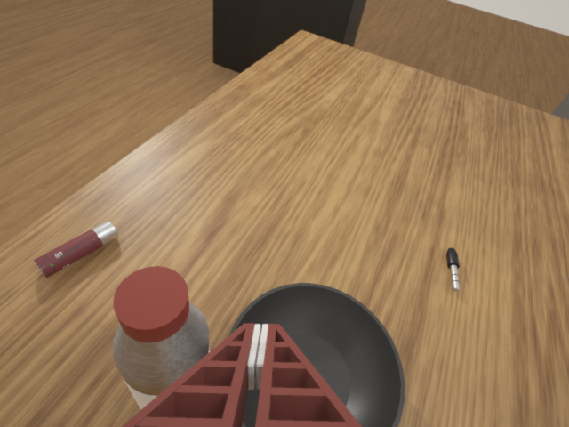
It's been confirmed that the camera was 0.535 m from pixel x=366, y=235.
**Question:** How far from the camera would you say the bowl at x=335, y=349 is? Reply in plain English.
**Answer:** The depth of the bowl at x=335, y=349 is 0.402 m.

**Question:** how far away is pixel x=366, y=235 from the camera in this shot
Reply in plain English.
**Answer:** The camera sees pixel x=366, y=235 at a depth of 0.535 m.

